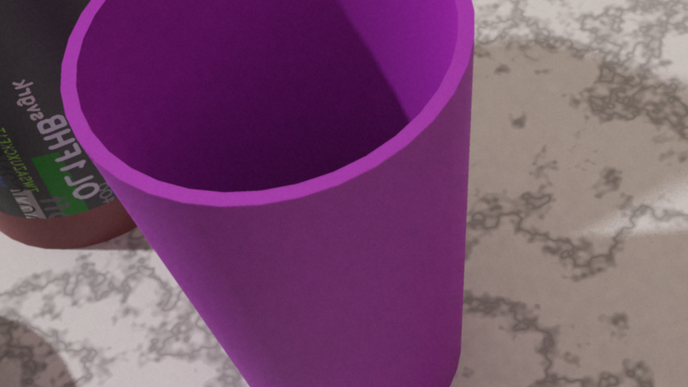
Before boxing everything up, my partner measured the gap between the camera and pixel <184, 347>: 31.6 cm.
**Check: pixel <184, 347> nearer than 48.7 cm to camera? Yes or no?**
Yes

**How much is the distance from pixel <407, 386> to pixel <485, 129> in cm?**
9.5 cm

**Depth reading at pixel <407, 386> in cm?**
27.4 cm

